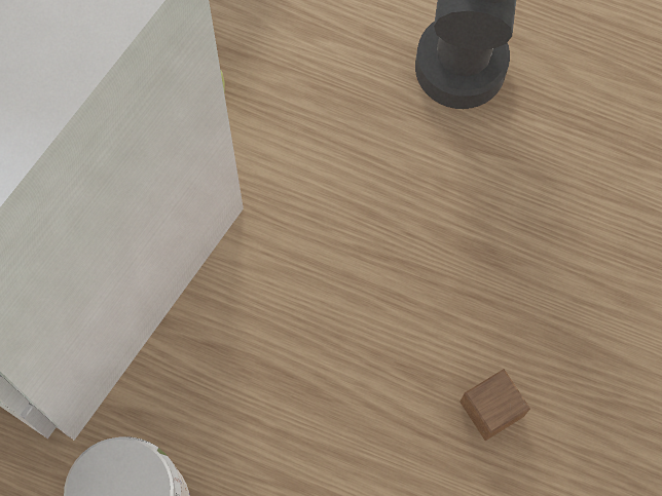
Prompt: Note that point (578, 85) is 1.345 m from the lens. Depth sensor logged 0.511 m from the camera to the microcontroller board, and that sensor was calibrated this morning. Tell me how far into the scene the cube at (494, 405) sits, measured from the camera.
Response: 1.188 m

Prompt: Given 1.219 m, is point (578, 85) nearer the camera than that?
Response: no

